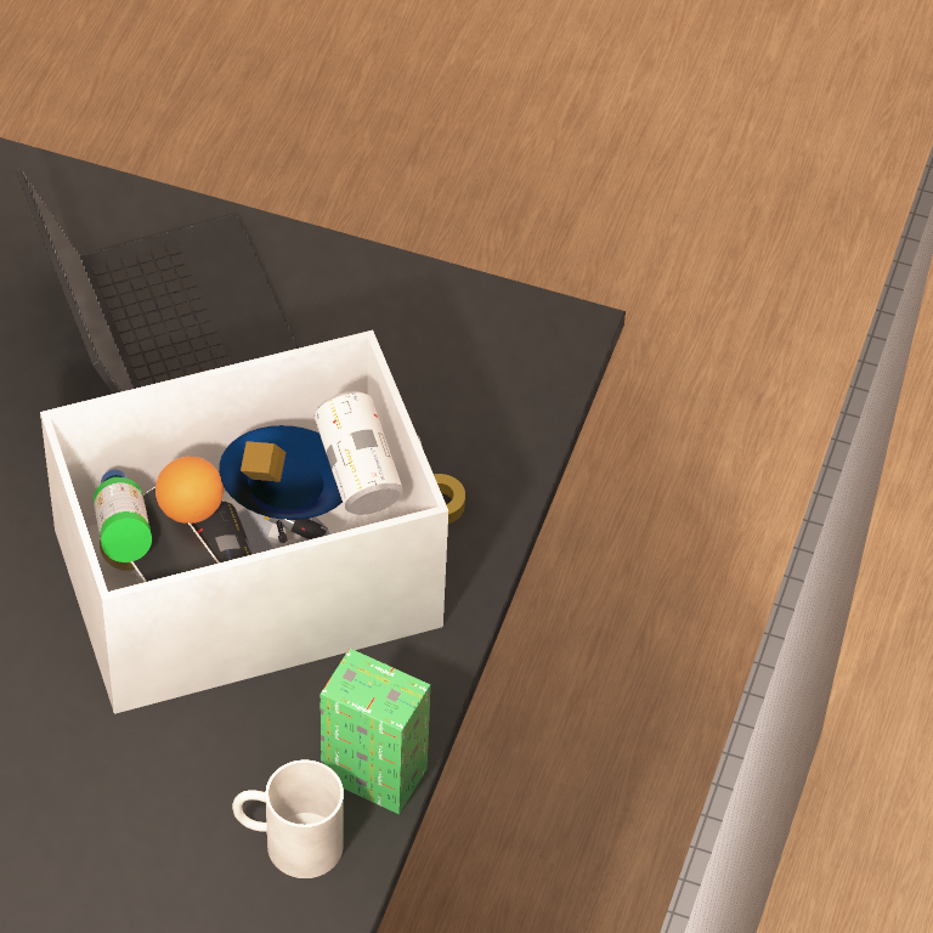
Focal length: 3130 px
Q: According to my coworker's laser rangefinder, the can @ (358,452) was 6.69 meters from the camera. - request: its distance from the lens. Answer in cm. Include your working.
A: Distance from the camera = 669.0 cm (your figure)
Answer: 669.0 cm
